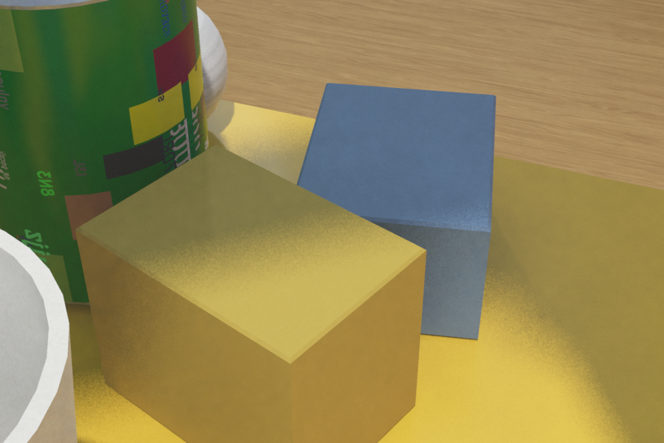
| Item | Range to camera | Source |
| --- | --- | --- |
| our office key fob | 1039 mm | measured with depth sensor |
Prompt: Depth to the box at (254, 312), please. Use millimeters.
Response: The box at (254, 312) sits 239 mm from the camera.

